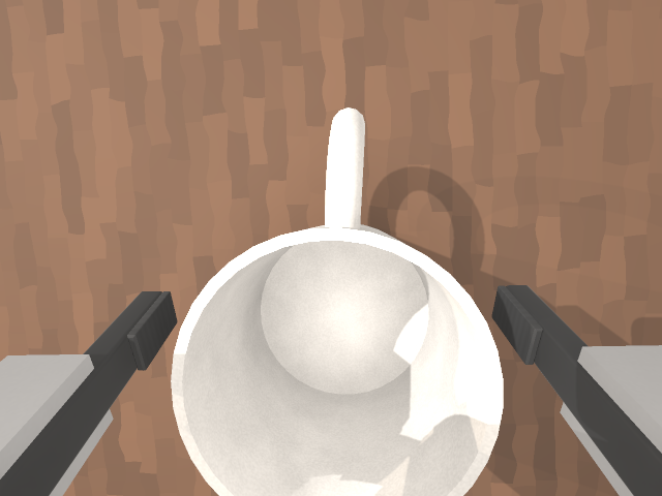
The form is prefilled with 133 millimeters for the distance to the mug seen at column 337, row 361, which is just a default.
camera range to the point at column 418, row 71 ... 153 millimeters
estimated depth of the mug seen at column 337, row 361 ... 162 millimeters
